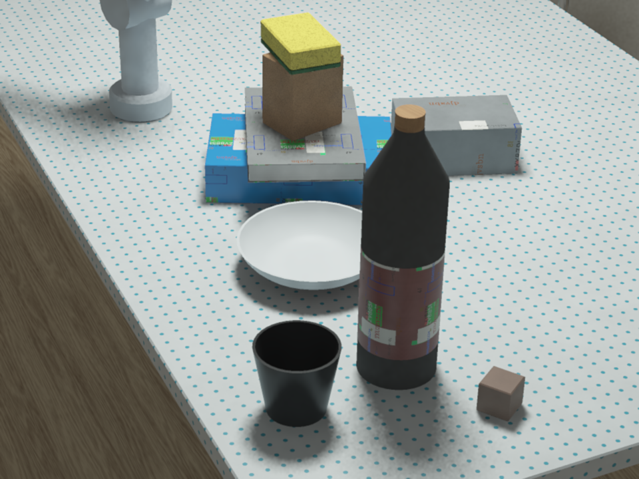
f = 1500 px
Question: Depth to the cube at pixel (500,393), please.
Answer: 1.54 metres

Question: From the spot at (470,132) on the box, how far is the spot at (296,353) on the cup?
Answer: 0.51 metres

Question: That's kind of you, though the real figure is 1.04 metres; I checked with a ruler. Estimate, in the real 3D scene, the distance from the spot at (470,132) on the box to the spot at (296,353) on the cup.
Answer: 1.04 metres

